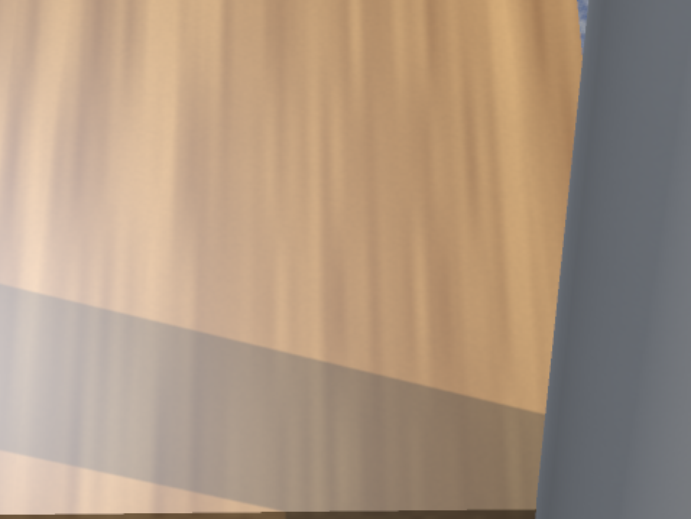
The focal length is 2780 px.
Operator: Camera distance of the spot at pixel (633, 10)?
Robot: 24.7 cm.
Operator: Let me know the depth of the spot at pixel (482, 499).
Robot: 32.4 cm.
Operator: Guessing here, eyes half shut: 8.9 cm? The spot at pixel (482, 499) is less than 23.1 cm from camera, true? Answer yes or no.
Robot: No.
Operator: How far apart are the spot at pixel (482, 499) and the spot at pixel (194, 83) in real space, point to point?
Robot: 7.4 cm.
